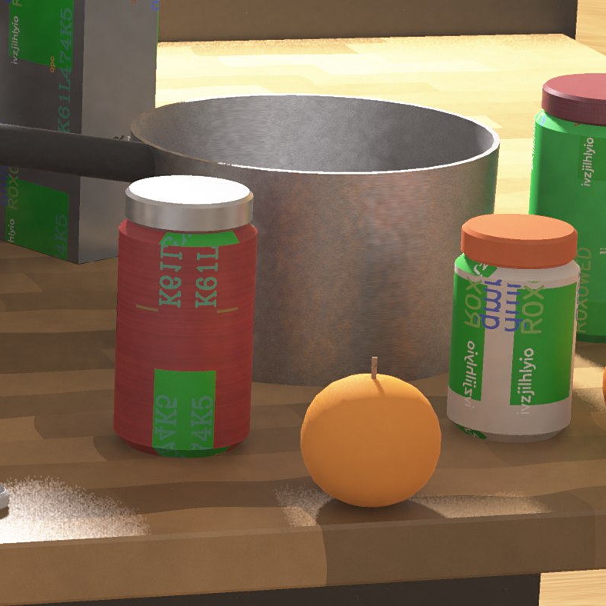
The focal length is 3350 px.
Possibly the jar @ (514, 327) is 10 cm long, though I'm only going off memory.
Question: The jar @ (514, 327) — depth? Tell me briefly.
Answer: Somewhere near 164 cm.

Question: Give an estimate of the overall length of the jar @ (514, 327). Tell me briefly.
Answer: around 11 cm

